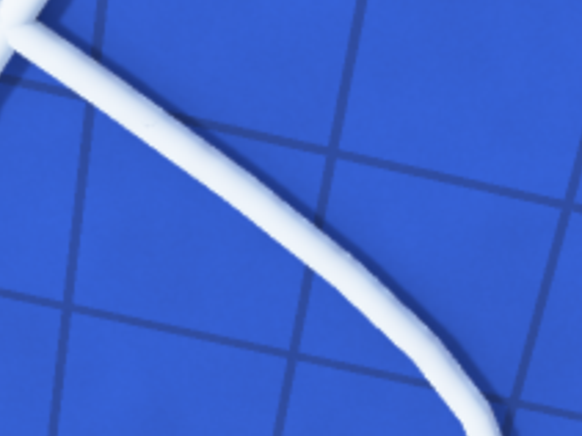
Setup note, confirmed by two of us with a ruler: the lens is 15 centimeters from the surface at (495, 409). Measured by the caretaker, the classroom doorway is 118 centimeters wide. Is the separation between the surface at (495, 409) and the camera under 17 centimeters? Yes.
